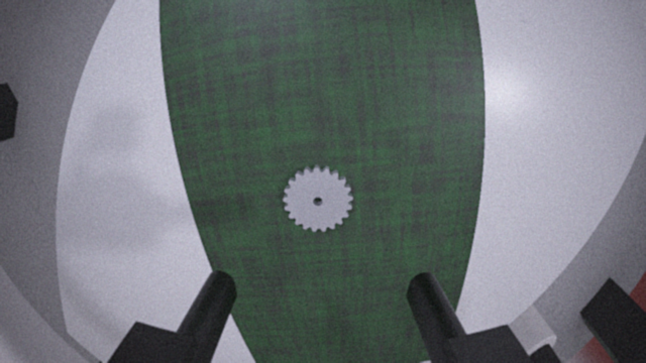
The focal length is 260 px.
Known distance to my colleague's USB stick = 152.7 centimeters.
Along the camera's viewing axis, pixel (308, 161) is 18.4 centimeters out.
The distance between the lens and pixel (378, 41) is 15.5 centimeters.
